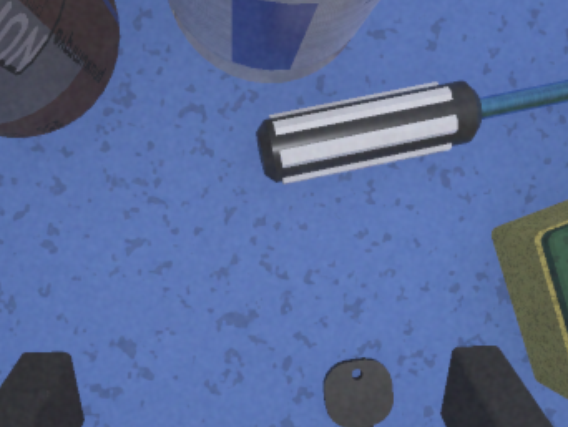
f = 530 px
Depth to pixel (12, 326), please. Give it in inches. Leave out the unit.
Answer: 6.8
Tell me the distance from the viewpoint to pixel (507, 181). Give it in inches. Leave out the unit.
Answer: 7.4
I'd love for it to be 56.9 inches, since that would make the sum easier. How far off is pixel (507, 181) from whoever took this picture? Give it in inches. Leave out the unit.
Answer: 7.4
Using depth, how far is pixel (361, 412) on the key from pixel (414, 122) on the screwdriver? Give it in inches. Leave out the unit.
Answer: 3.9
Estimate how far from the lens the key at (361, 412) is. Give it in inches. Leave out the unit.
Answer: 7.2
